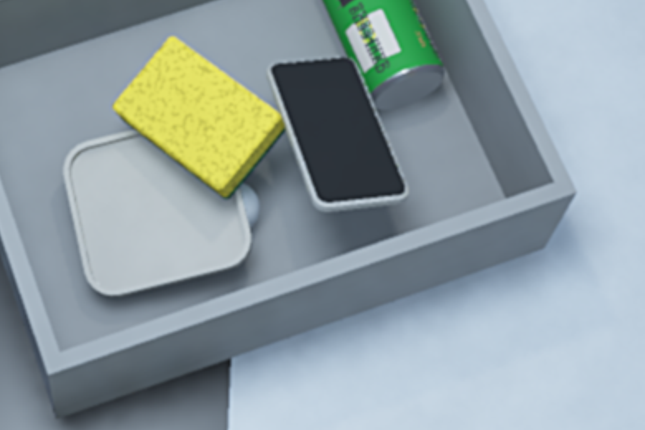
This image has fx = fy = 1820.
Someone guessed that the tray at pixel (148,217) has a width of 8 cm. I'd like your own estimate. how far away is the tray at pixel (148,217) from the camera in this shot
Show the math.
True size ~ 10.9 cm
Opposite edges: (75, 225), (213, 191)
Size in the image = sqrt((213 - 75)**2 + (225 - 191)**2) = 142 px
Distance from the camera = focal length * true size / size in the image = 1820 * 10.9 / 142 = 139.7 cm
